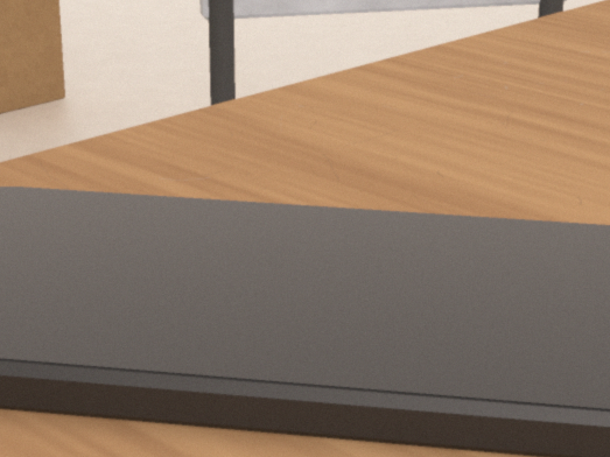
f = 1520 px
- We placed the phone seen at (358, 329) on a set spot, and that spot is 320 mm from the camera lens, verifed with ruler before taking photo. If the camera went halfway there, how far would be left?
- 160 mm.
